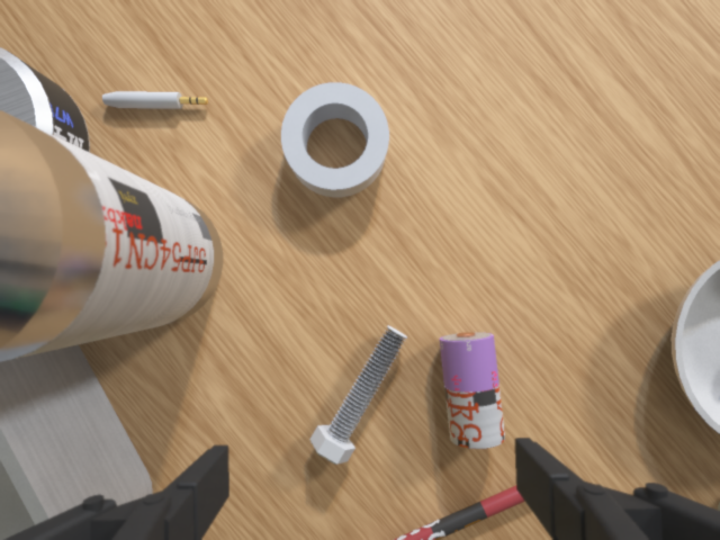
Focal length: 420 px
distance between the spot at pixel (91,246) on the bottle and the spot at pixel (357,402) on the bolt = 0.14 meters.
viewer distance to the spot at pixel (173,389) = 0.22 meters.
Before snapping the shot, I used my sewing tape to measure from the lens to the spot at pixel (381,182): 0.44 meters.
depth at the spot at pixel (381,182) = 0.44 meters.
